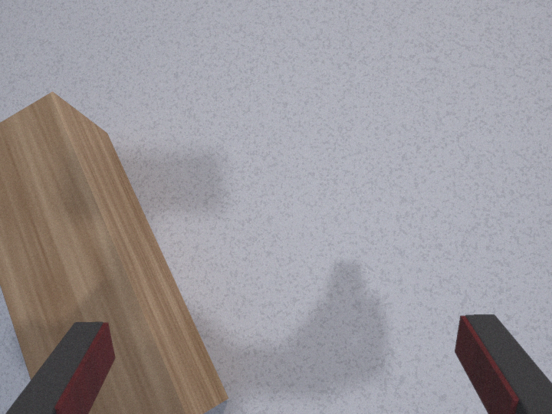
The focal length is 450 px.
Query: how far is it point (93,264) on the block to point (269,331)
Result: Somewhere around 3.2 inches.
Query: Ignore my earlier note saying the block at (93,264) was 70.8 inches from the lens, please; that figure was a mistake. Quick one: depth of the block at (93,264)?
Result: Approximately 6.8 inches.
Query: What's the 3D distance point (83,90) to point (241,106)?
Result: Close to 3.7 inches.
